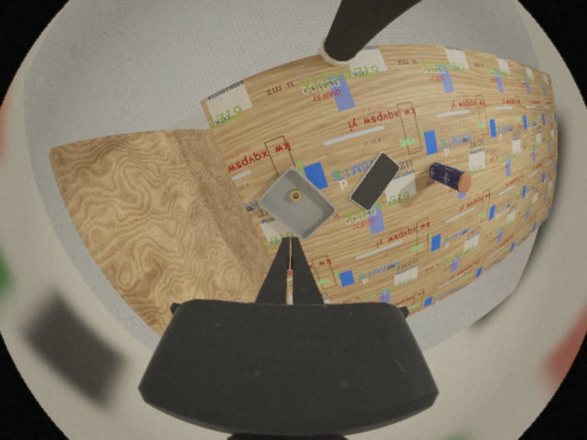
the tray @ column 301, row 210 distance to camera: 500 mm
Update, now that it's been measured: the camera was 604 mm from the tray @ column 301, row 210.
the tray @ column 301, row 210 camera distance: 604 mm
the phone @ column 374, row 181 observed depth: 561 mm
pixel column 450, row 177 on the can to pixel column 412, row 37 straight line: 1931 mm
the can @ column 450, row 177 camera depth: 440 mm
